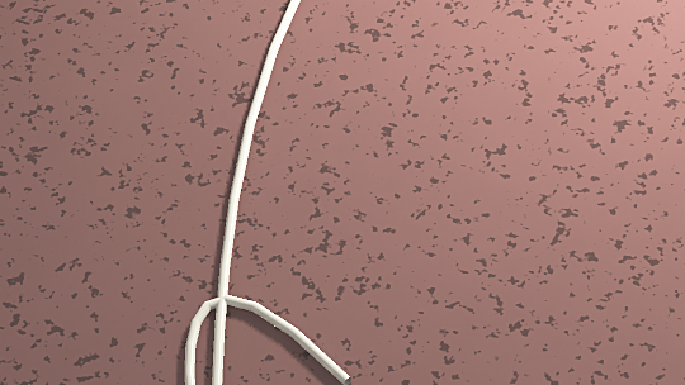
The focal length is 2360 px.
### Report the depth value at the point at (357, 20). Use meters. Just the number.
1.47

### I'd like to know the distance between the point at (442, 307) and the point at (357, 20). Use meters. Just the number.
0.22

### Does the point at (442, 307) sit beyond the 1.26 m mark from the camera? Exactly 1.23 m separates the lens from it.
no

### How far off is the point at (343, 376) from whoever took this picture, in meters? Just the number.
1.2

